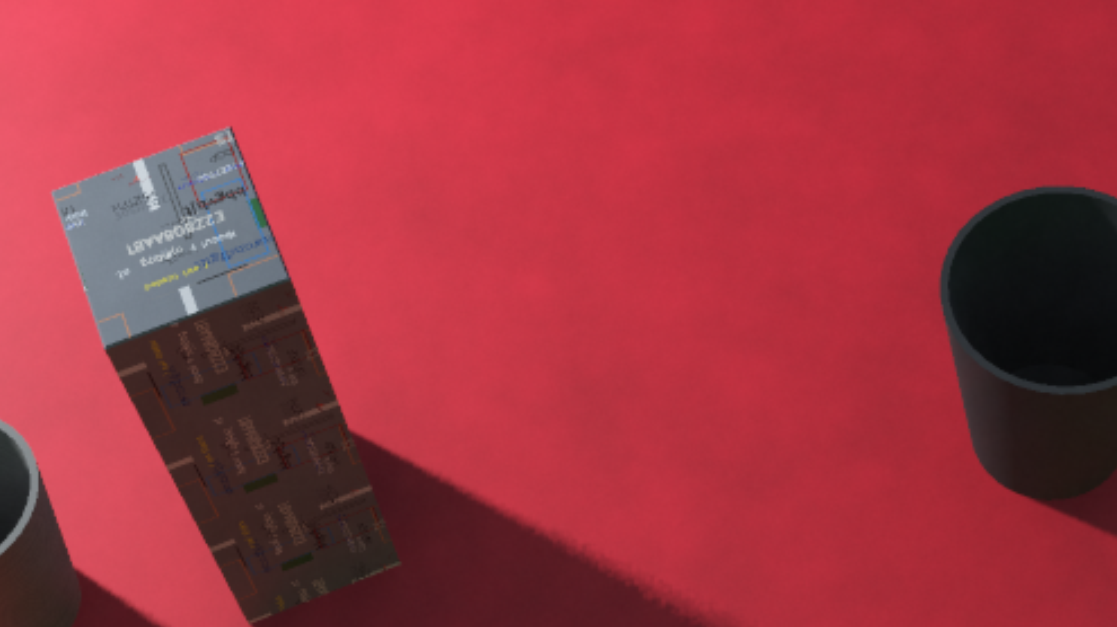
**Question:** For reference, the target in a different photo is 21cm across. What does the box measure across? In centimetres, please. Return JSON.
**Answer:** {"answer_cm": 6.1}

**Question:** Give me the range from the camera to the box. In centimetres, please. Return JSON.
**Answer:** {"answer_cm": 84.7}

